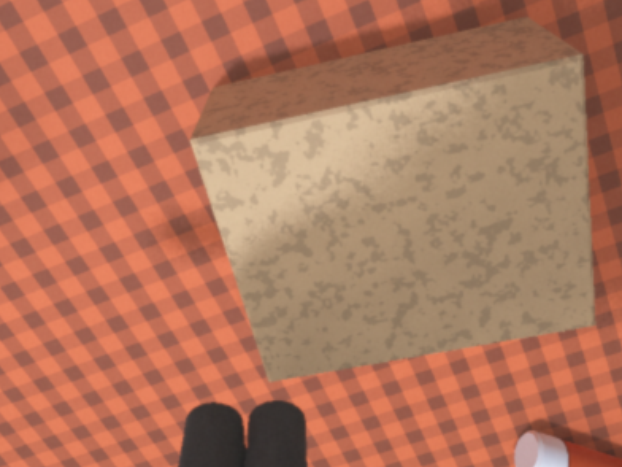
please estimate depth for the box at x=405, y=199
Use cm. Approximately 12.1 centimetres.
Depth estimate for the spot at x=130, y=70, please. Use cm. 14.2 centimetres from the camera.
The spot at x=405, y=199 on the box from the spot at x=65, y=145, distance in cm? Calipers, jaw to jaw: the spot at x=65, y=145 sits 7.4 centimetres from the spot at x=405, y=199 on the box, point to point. 7.4 centimetres
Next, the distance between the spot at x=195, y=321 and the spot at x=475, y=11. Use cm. Straight line: 9.4 centimetres.
